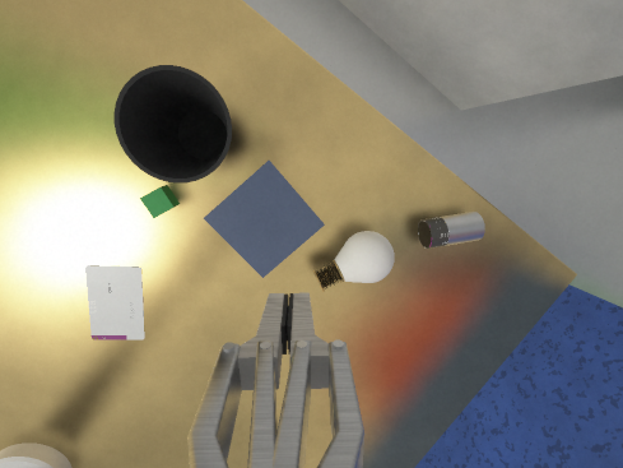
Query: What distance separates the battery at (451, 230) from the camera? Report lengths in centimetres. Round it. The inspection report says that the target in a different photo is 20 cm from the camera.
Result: 34 cm
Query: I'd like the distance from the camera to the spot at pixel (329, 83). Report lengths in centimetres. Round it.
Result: 31 cm
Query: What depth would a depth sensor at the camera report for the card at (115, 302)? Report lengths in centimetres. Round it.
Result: 34 cm
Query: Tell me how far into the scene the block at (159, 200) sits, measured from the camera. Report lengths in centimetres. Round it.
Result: 30 cm
